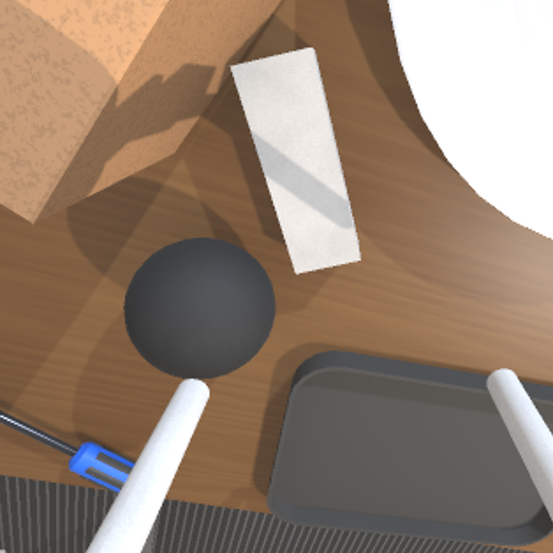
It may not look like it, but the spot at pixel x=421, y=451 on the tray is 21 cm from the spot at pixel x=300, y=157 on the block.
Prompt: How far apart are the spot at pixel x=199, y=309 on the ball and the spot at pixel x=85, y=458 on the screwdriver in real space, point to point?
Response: I get 17 cm.

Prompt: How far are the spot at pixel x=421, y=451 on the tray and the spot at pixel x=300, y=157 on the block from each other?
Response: It's 21 cm, as stated.

